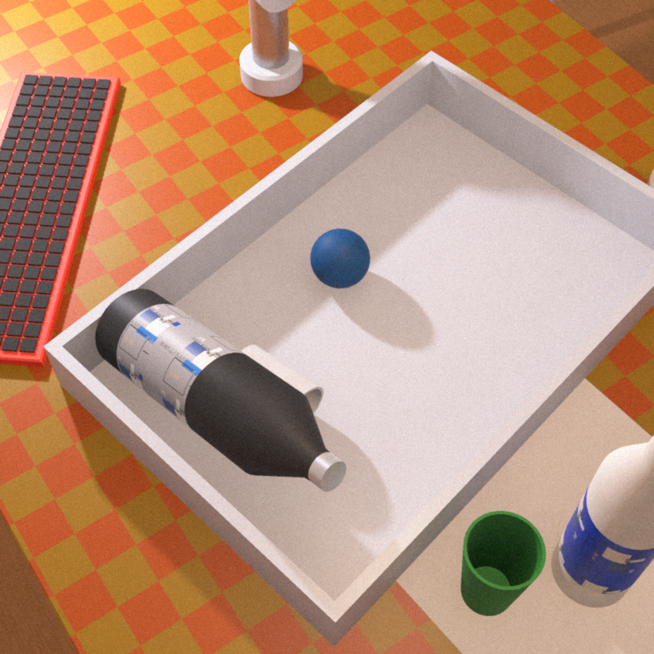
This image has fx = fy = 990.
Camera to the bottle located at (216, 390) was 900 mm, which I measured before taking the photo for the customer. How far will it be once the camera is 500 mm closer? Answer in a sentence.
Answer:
It works out to 400 mm.
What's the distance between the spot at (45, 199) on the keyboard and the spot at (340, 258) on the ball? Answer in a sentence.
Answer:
It comes to 374 mm.
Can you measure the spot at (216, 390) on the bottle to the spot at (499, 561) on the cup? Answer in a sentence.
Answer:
I get 312 mm.
